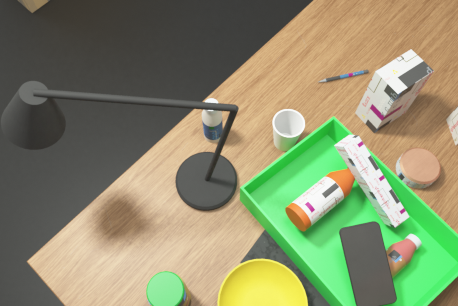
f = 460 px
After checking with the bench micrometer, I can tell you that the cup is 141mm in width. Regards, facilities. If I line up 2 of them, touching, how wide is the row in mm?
282mm
